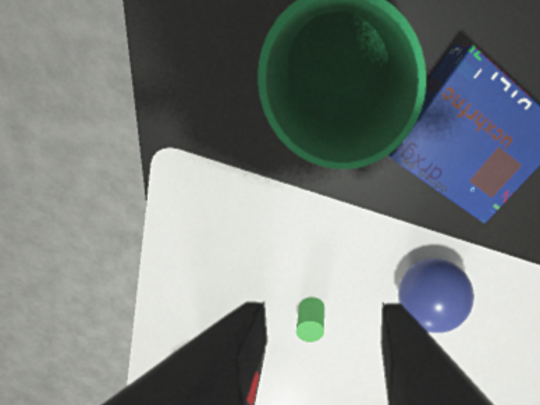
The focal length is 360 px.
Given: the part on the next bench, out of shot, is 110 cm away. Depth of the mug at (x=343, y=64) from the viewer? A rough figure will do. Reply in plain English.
Its depth is about 22 cm.
